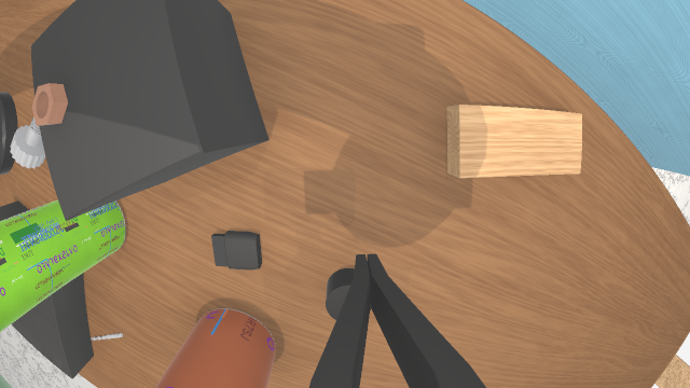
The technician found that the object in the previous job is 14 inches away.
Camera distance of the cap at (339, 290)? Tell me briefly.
About 6.7 inches.
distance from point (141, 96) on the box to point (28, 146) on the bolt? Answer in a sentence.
The distance is about 8 inches.
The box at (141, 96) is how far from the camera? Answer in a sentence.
It's about 3.1 inches away.
